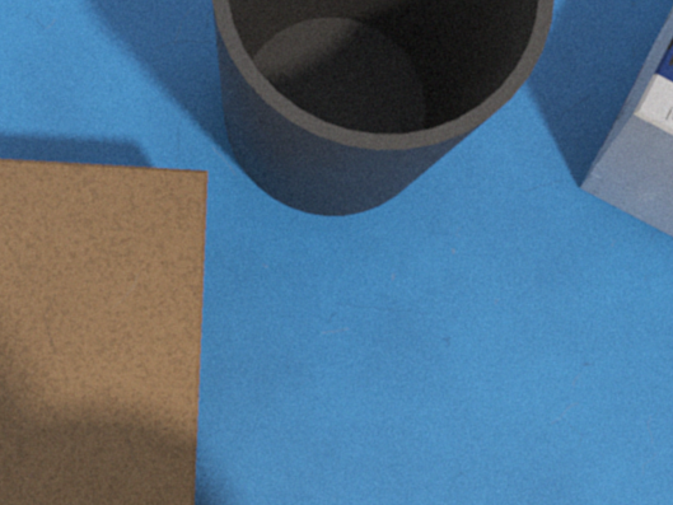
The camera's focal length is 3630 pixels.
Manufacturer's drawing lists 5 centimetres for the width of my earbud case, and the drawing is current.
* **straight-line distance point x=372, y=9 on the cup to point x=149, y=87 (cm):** 5
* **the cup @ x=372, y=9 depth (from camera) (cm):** 77
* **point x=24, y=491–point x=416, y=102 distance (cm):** 13
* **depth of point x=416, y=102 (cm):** 78
